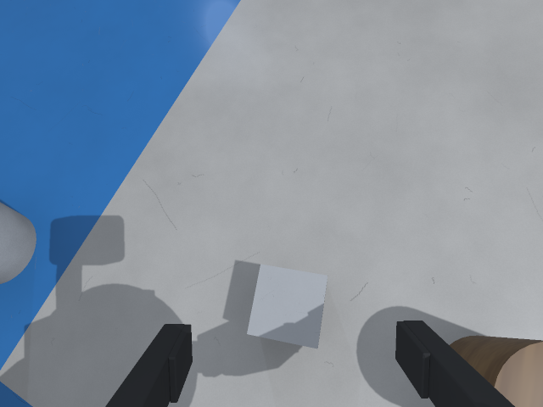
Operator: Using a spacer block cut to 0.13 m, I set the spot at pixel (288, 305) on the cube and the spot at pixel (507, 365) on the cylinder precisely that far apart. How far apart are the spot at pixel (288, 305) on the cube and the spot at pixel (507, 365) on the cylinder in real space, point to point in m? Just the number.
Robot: 0.13
